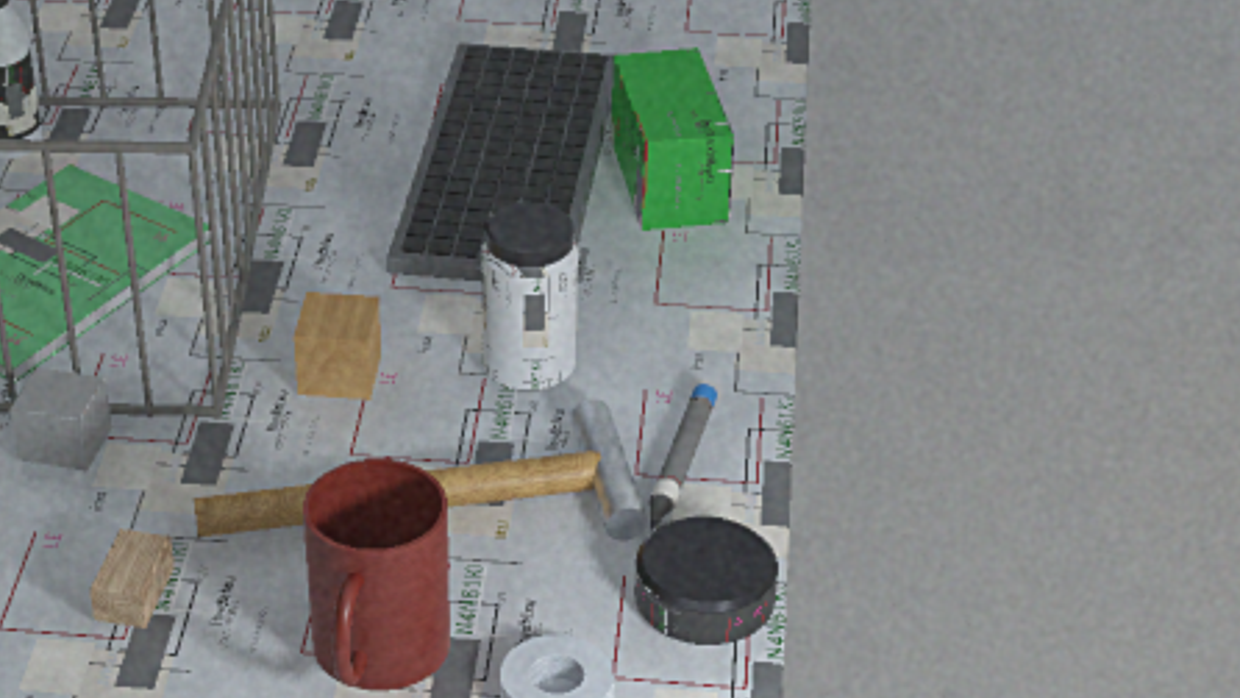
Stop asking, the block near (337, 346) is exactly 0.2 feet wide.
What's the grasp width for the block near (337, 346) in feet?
0.2 feet
